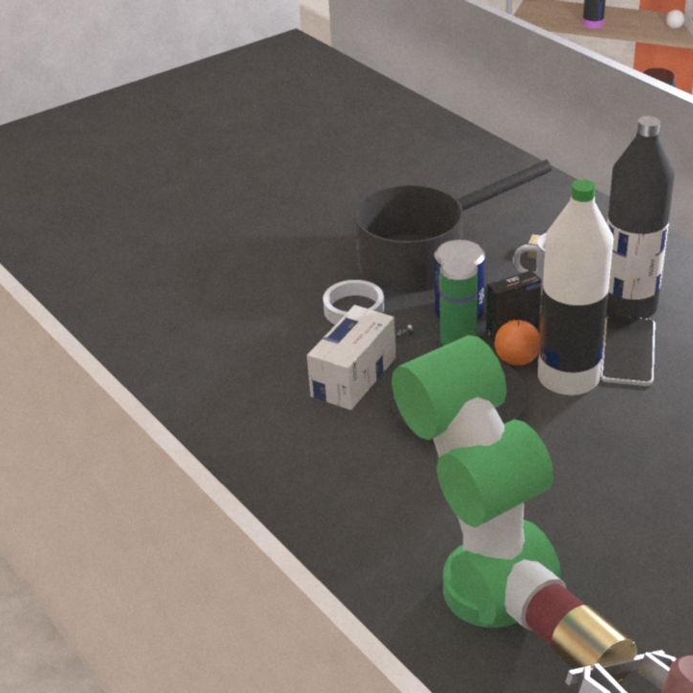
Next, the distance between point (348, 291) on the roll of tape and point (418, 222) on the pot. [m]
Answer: The distance is about 0.2 m.
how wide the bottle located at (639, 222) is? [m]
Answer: Around 0.09 m across.
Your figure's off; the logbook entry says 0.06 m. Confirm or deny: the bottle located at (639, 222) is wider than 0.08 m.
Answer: No.
